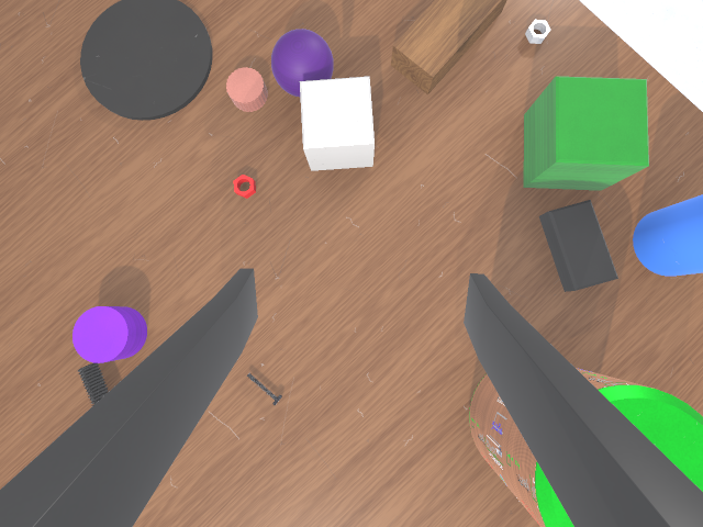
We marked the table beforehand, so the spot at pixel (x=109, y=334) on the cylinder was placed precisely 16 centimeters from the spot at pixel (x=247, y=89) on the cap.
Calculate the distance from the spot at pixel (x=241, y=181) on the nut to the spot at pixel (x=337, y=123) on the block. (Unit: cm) 7.2
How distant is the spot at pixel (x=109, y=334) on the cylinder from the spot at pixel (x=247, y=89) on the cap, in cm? 16
